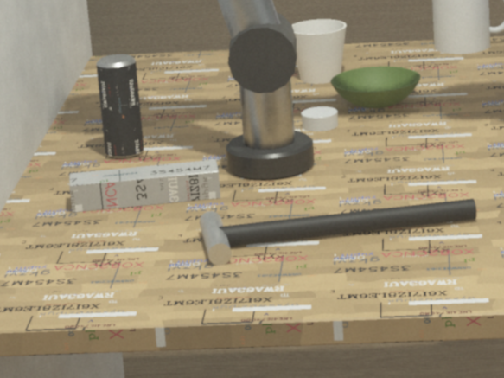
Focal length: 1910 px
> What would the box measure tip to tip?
0.19 m
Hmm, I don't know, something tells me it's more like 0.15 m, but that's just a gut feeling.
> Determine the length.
0.19 m
